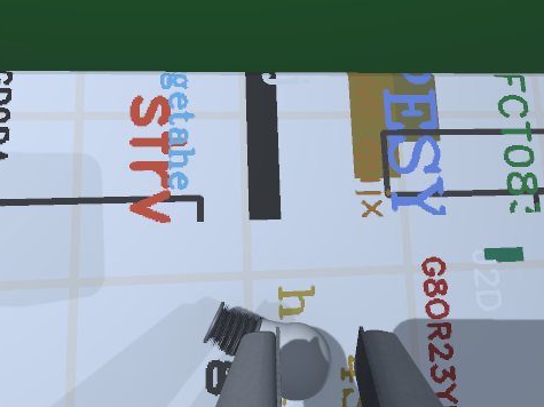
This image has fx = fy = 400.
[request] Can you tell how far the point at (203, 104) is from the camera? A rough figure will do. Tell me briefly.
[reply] Maybe 12 cm.
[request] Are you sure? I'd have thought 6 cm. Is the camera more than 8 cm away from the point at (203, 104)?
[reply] Yes
